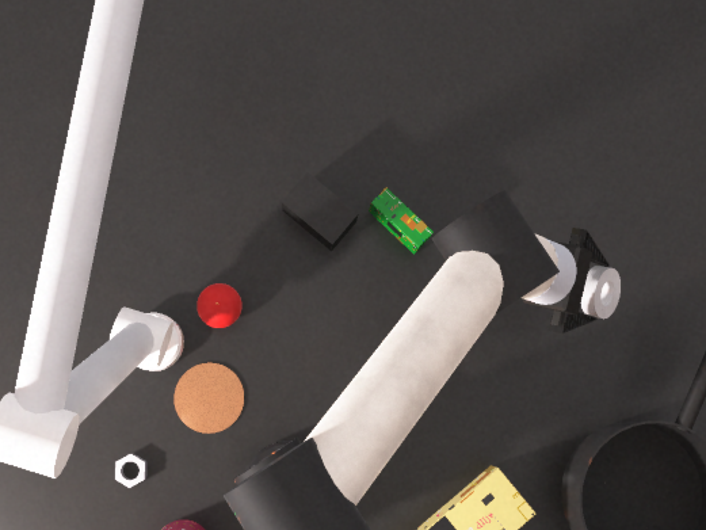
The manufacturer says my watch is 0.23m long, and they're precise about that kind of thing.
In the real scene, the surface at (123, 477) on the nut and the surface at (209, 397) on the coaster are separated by 0.152m, point to point.
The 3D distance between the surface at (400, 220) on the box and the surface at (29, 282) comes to 0.514m.
